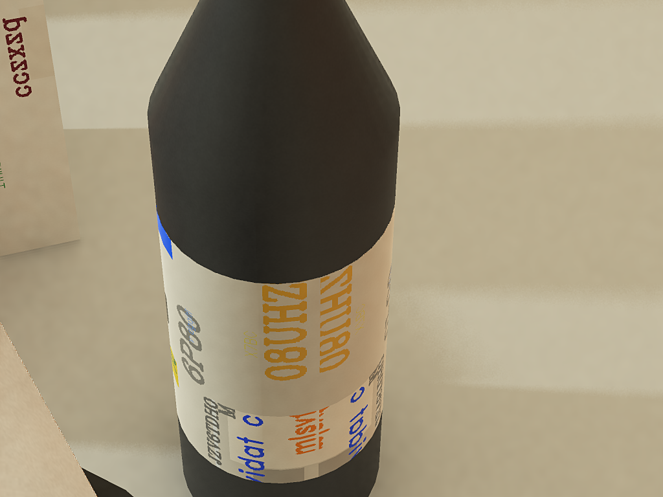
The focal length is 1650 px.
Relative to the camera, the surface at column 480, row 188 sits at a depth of 73 centimeters.
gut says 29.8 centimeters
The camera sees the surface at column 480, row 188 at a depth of 73 centimeters.
